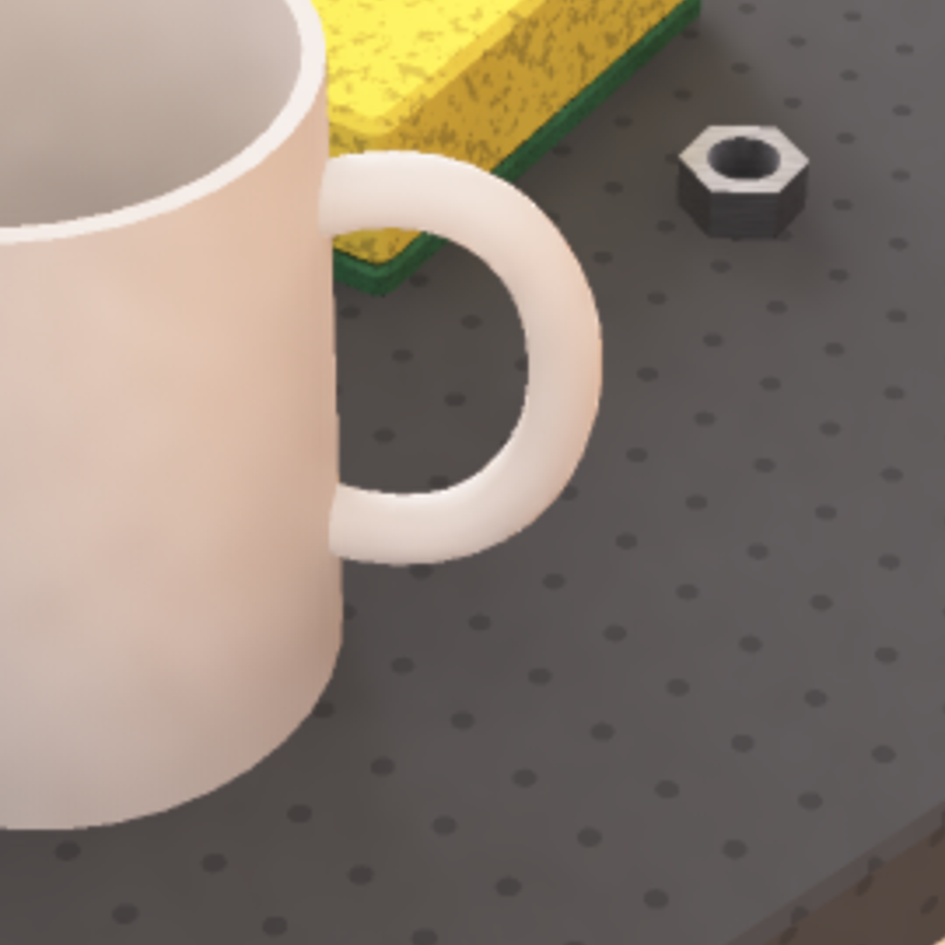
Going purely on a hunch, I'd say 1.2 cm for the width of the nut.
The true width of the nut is 2.1 cm.
